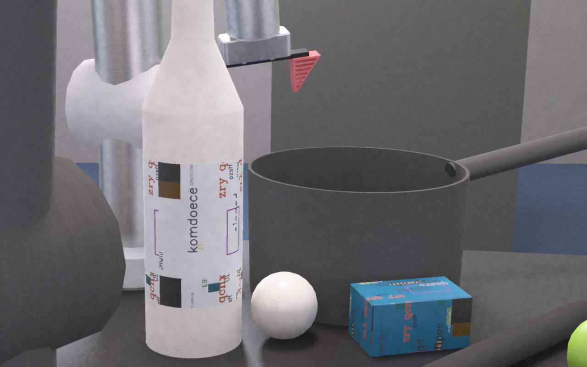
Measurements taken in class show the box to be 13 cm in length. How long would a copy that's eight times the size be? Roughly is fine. 104 cm
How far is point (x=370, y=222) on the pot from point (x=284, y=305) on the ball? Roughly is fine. around 13 cm
